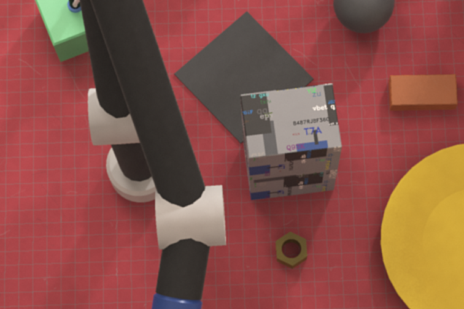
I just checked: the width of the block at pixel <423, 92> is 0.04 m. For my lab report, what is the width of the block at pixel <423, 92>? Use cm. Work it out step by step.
Real span = 4.0 cm (your figure)
There's nothing to calculate: the width is 4.0 cm.
